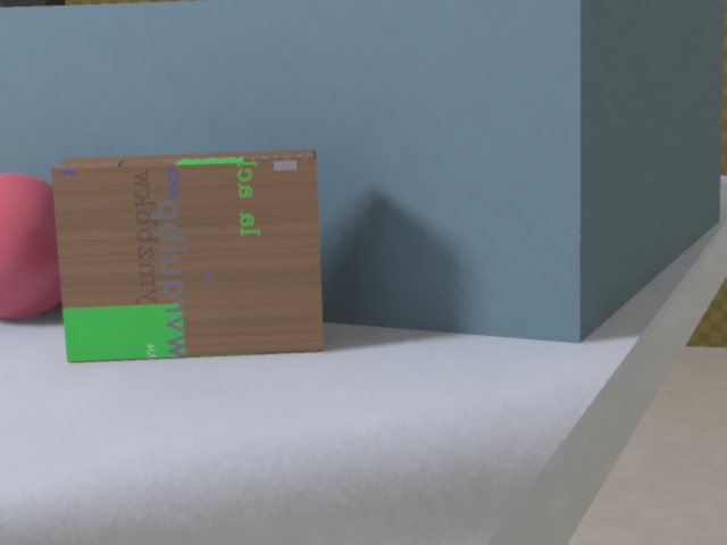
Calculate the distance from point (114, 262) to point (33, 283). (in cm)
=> 6.6
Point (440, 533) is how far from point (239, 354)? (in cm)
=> 16.8
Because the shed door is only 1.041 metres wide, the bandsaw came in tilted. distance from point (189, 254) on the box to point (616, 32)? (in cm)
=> 17.2
